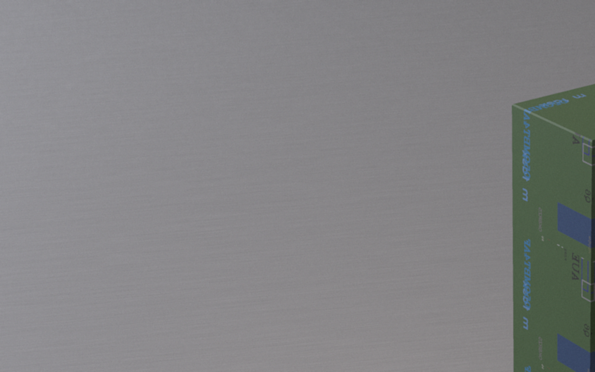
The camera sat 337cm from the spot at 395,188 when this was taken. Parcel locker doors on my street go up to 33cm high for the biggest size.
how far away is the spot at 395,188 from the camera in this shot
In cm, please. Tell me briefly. Using the given value, 337cm.
